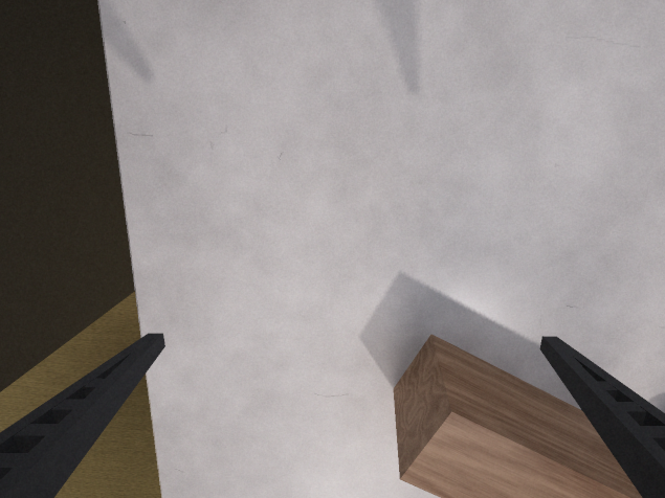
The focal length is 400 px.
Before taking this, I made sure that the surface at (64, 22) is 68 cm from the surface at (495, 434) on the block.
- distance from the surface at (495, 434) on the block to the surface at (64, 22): 68 cm
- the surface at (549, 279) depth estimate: 20 cm
